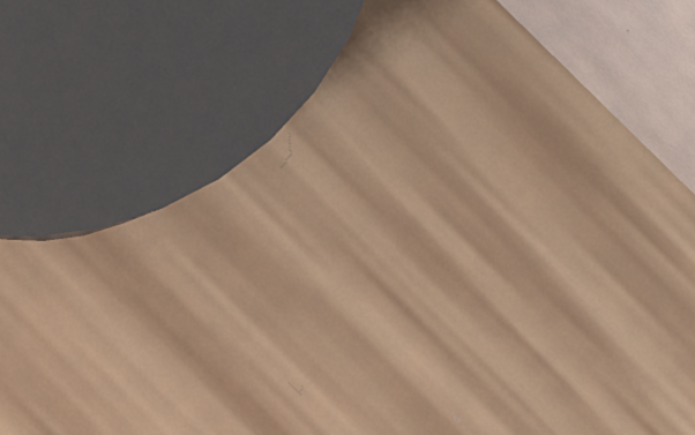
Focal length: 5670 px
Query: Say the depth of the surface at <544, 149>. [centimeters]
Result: 115.7 centimeters
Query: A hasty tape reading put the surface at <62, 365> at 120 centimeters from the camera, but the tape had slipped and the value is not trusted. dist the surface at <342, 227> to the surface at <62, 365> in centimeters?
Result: 6.3 centimeters
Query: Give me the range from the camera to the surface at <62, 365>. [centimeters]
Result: 114.6 centimeters
